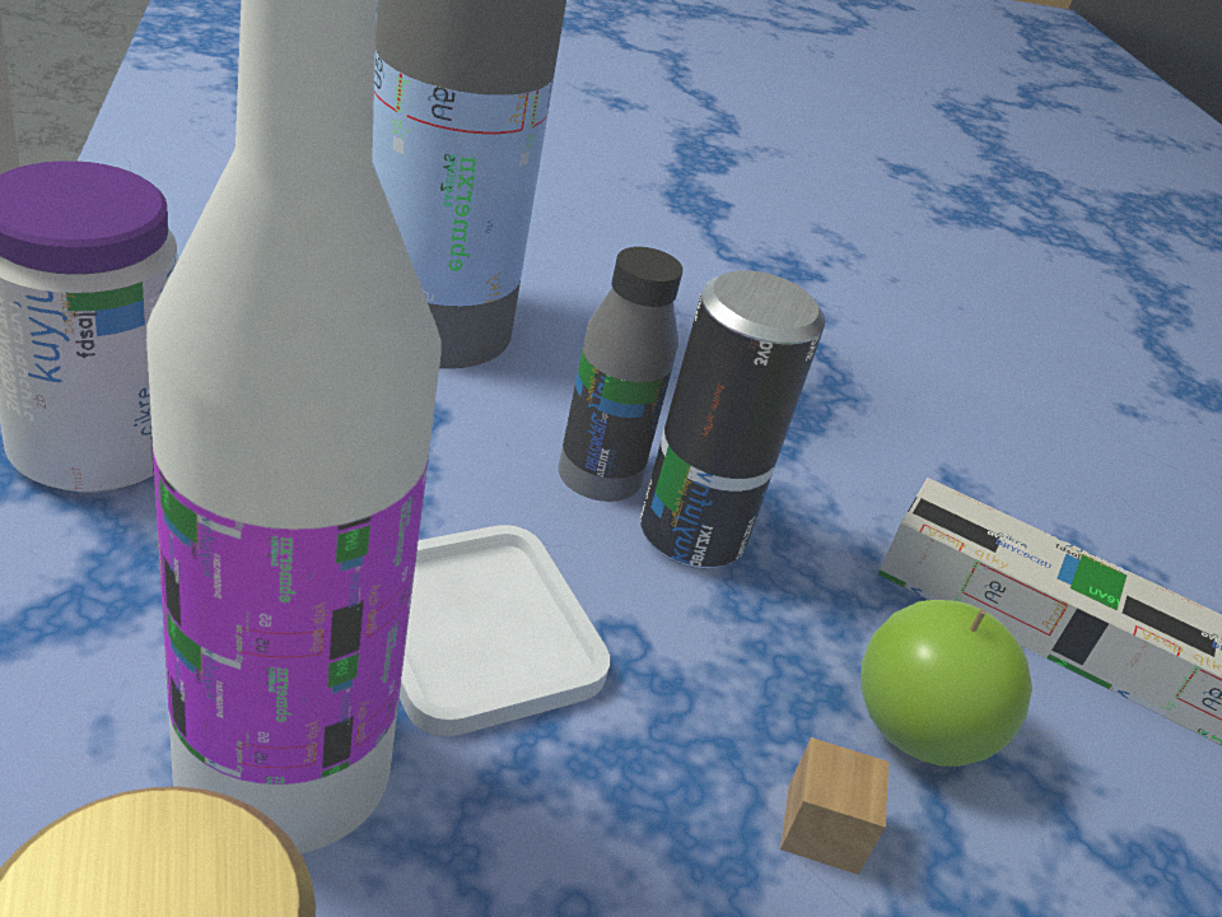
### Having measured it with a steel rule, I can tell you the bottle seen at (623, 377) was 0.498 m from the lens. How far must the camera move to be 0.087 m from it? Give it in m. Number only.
0.411

